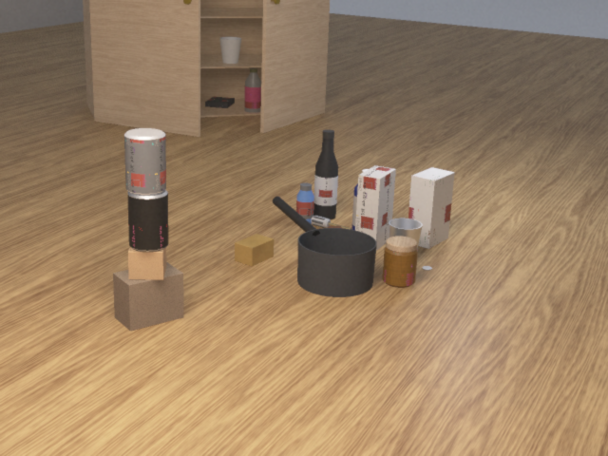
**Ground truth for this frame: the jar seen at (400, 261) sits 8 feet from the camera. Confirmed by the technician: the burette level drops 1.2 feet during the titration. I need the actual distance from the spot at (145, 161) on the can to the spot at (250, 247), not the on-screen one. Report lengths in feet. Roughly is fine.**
2

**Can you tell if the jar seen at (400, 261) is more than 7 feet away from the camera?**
Yes

